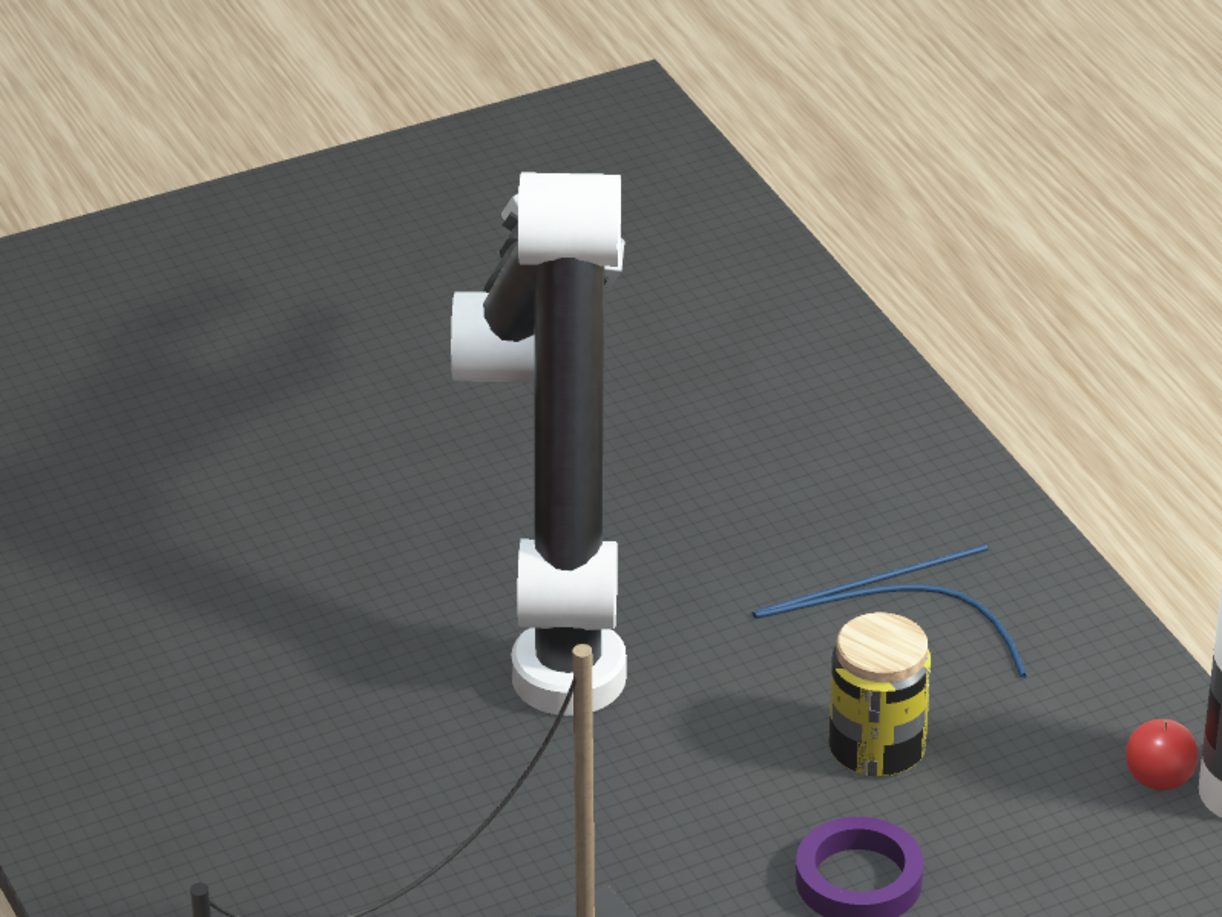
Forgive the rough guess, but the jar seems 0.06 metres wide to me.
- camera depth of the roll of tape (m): 3.64
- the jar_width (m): 0.08
